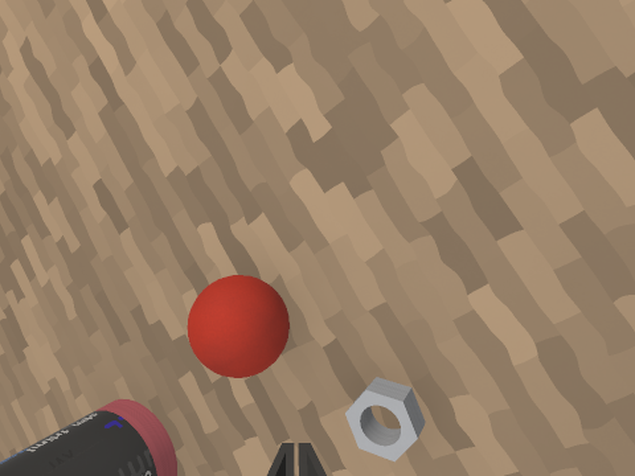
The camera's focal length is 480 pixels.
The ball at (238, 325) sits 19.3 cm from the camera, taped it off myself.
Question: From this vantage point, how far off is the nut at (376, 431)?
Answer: about 21.1 cm

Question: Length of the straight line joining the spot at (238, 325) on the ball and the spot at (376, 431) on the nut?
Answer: about 7.8 cm

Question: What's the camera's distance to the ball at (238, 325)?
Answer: 19.3 cm

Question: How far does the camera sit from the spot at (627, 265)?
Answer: about 17 cm

